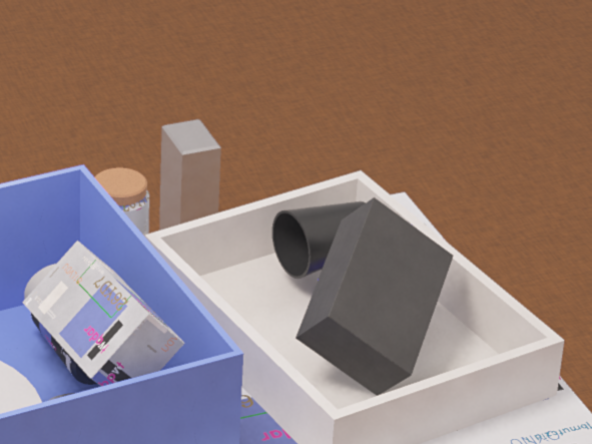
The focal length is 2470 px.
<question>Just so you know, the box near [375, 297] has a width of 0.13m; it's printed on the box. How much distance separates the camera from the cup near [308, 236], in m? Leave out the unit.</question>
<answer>2.8</answer>
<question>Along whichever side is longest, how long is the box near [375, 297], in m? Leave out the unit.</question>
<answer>0.19</answer>
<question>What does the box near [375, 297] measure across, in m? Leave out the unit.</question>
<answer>0.13</answer>
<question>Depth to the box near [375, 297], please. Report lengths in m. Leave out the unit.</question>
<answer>2.67</answer>
